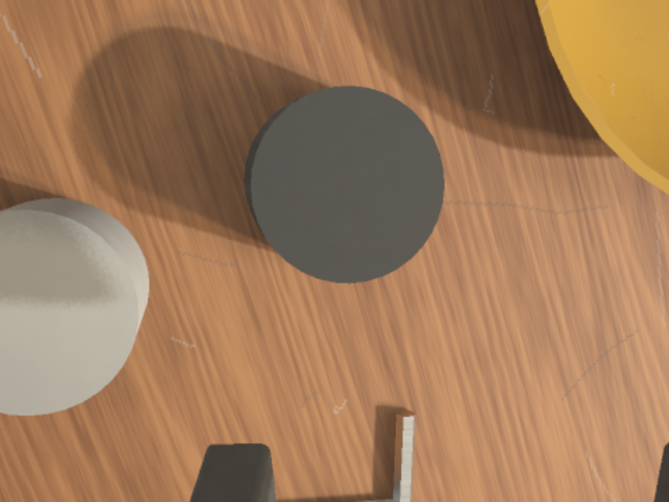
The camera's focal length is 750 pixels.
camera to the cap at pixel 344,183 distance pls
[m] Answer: 0.174 meters
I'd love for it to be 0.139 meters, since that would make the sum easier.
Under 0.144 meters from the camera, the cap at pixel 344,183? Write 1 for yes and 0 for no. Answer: 0
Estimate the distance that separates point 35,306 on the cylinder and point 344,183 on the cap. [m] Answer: 0.071 meters
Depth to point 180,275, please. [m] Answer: 0.198 meters
